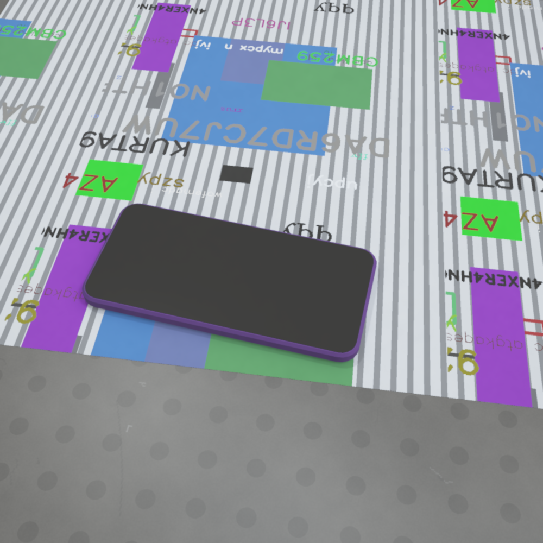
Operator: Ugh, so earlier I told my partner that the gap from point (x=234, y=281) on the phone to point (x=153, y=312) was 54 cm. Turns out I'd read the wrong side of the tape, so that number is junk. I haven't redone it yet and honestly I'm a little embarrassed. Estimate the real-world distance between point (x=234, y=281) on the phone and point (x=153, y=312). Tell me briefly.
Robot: About 4.9 cm apart.
